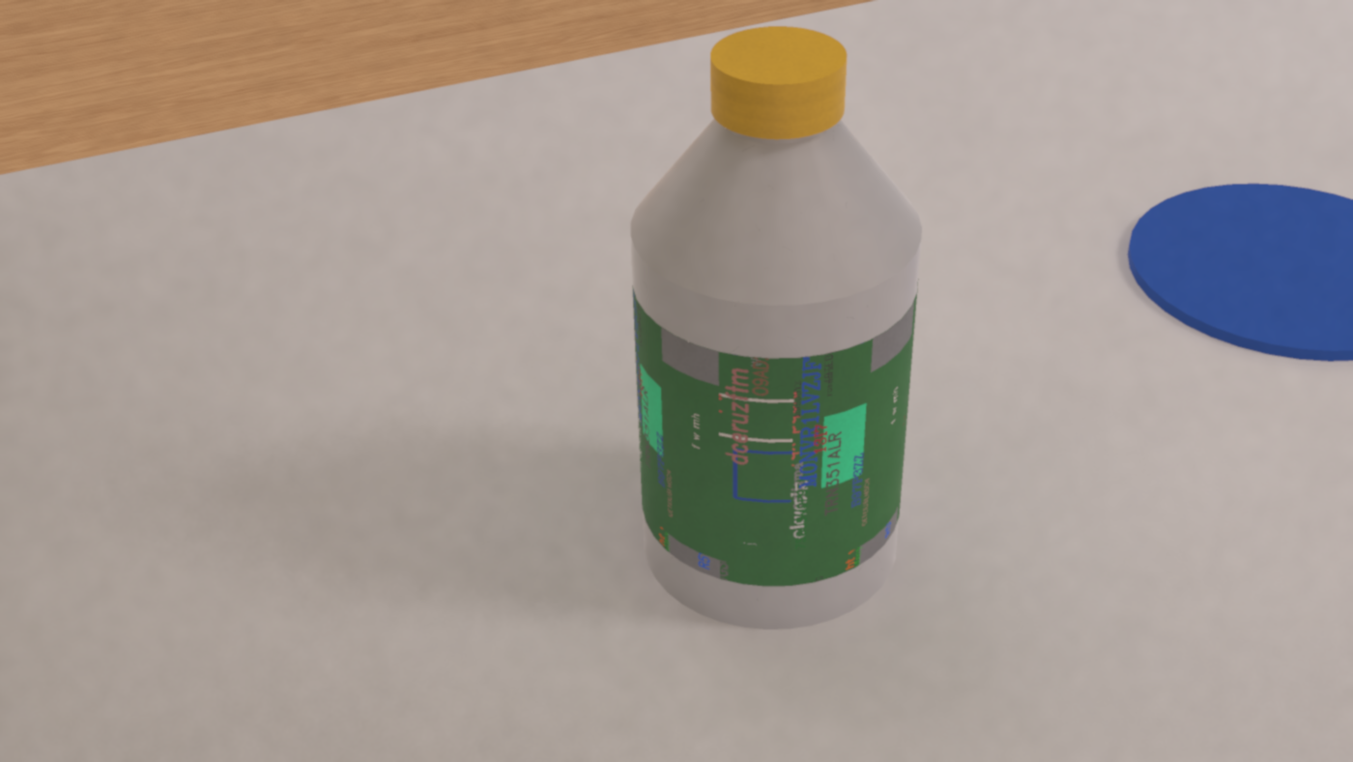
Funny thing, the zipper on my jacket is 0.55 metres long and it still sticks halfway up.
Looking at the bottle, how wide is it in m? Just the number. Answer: 0.065
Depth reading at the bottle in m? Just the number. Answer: 0.357
